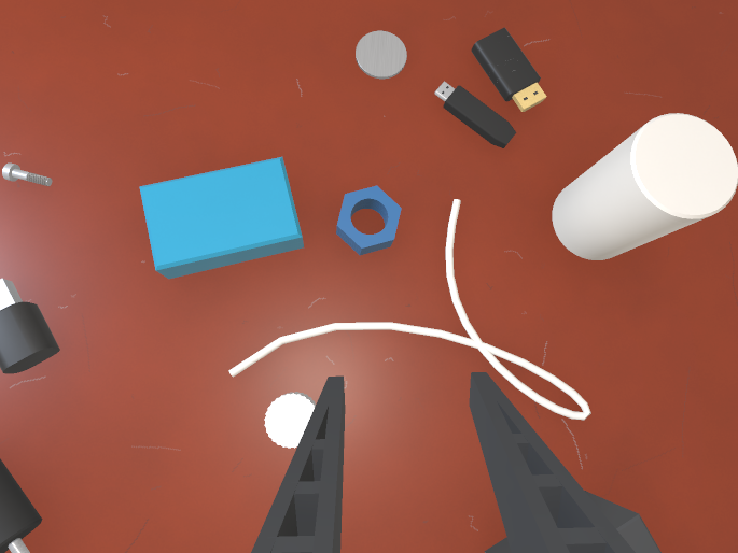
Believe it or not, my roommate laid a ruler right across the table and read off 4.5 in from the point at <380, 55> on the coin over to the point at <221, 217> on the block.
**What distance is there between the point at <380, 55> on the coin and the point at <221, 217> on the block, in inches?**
4.5 in

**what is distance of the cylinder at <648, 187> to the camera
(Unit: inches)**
7.1 in

